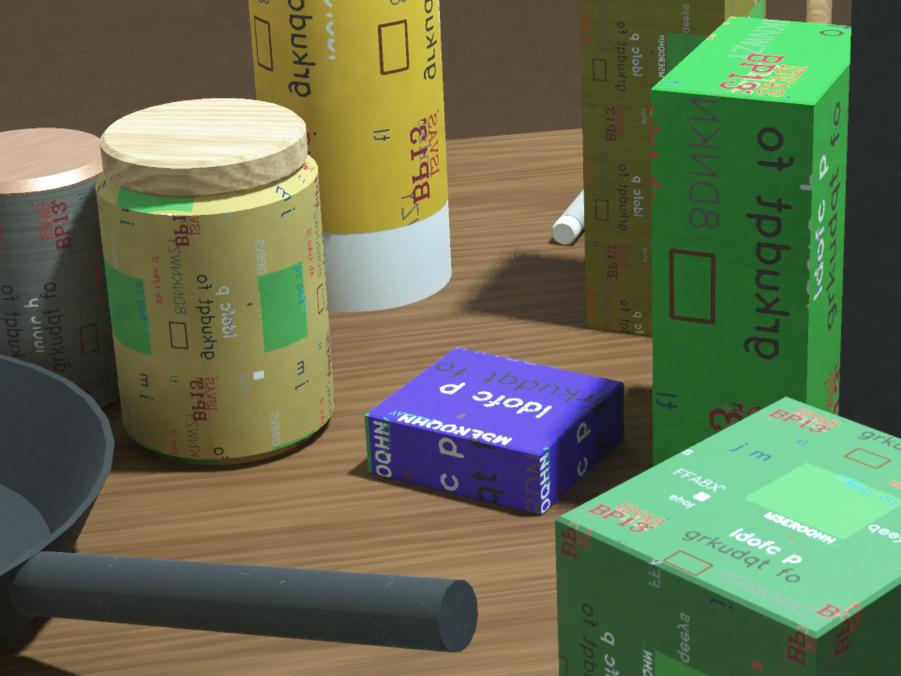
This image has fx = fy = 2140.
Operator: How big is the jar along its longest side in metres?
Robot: 0.15 m
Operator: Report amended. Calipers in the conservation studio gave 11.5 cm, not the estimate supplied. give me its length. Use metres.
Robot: 0.115 m
